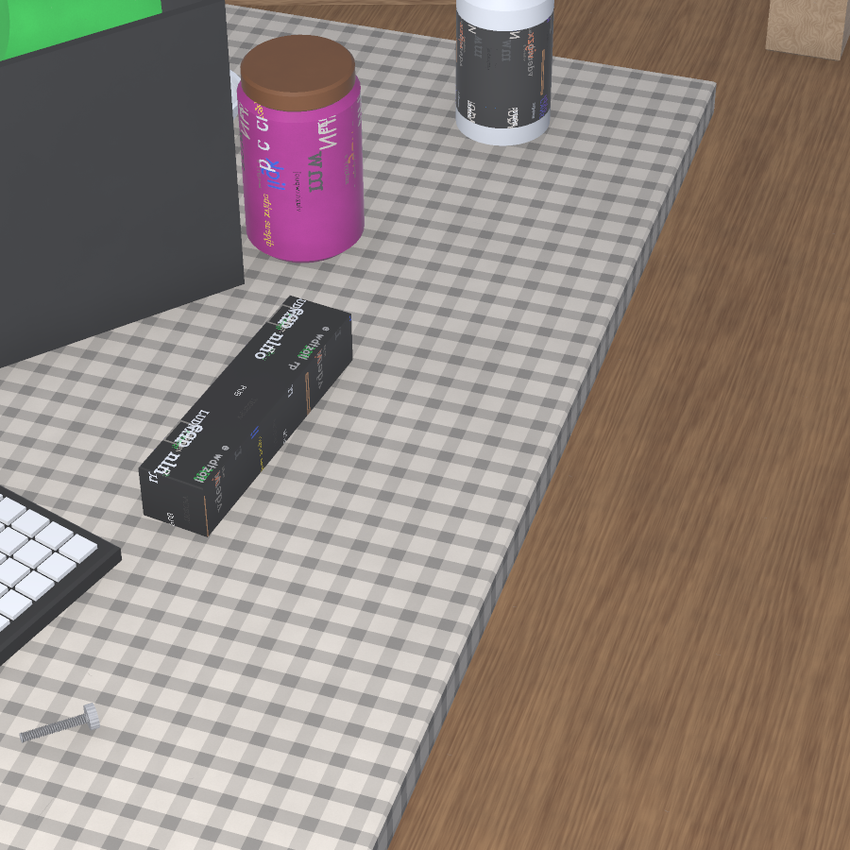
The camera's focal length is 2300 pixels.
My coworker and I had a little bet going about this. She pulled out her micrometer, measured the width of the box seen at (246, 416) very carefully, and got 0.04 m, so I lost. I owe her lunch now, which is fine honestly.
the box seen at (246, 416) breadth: 0.04 m
